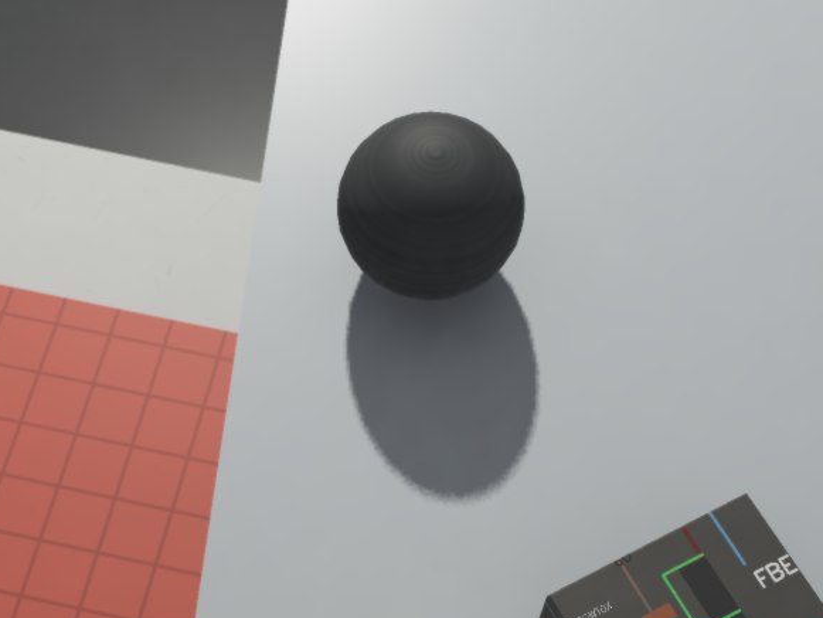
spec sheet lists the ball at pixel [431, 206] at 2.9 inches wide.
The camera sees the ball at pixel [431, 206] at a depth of 24.1 inches.
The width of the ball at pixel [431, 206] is 2.9 inches.
